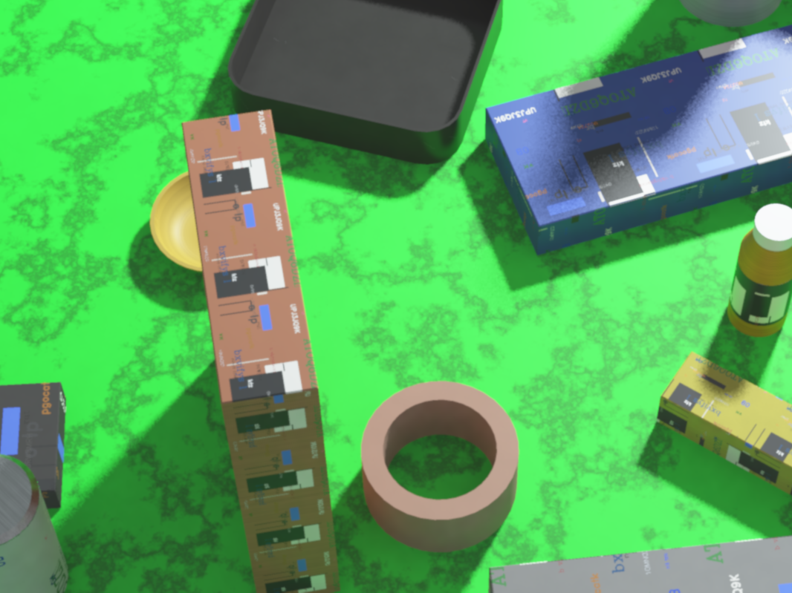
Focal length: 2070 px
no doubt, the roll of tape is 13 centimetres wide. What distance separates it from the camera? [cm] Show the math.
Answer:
Actual size = 13.0 cm (given)
Endpoints: (362, 466), (517, 466)
Apparent size = 517 - 362 = 155 px
Depth = focal length * actual size / apparent size = 2070 * 13.0 / 155 = 173.6 cm
